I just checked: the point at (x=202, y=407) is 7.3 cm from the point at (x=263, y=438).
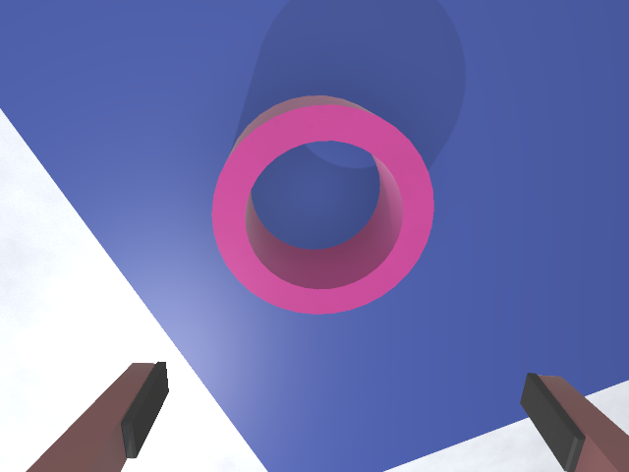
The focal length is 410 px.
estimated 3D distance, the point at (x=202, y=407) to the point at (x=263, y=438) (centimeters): 7.3
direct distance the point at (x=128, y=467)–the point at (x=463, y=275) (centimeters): 38.6
